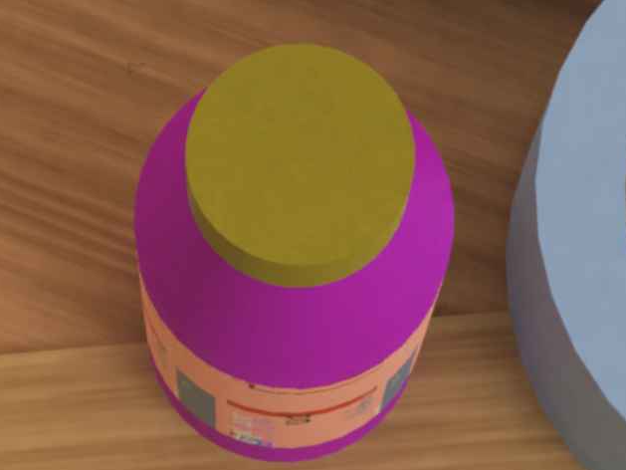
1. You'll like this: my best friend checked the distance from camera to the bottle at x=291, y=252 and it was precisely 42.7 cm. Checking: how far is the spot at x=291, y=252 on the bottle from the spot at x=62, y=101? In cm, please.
~14.8 cm
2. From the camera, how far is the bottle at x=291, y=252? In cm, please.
42.7 cm
